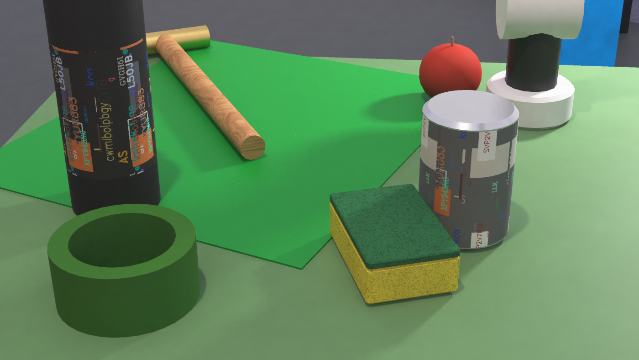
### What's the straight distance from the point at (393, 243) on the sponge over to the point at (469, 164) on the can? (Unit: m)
0.086 m

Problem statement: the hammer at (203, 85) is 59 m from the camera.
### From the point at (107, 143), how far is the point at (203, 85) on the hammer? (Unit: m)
0.253 m

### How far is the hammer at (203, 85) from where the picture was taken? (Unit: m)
That 59 m doesn't fit this picture. I'd estimate 1.01 m.

